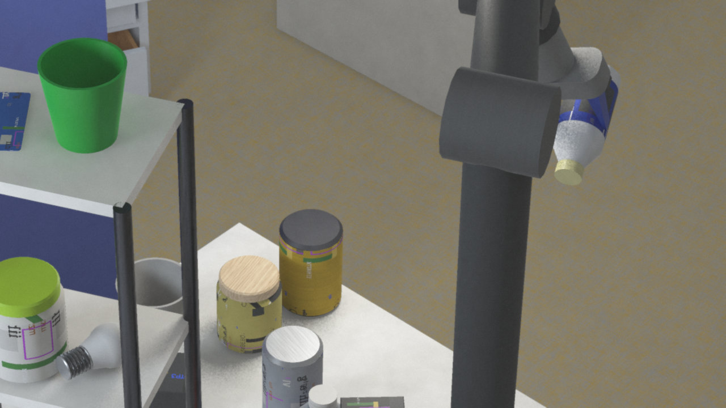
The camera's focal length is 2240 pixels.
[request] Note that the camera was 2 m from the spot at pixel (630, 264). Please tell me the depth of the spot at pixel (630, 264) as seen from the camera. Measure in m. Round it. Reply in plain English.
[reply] It's 2 m away.
